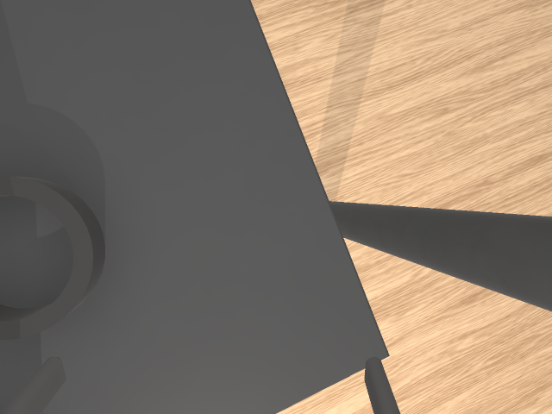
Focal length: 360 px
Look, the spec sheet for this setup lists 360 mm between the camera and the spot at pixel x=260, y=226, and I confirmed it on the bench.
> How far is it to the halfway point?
It works out to 180 mm.
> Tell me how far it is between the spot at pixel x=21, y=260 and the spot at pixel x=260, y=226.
It comes to 222 mm.
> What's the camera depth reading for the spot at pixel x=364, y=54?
1596 mm from the camera.
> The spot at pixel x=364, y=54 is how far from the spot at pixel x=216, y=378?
It comes to 1573 mm.
